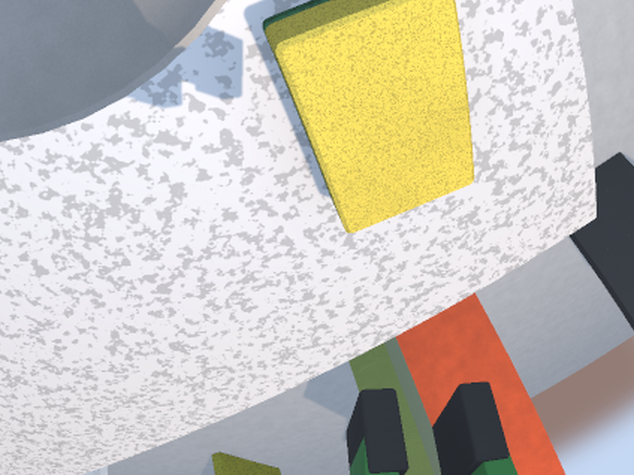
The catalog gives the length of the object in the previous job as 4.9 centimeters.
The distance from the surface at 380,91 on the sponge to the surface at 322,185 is 7.8 centimeters.
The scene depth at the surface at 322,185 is 26 centimeters.
